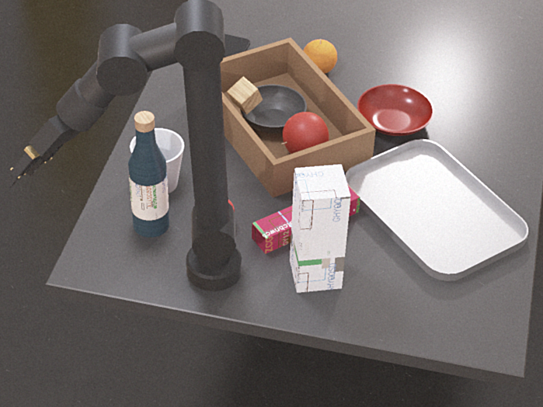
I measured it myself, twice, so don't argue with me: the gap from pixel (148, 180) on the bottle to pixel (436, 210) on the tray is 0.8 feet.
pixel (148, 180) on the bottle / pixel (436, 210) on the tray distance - 0.8 feet
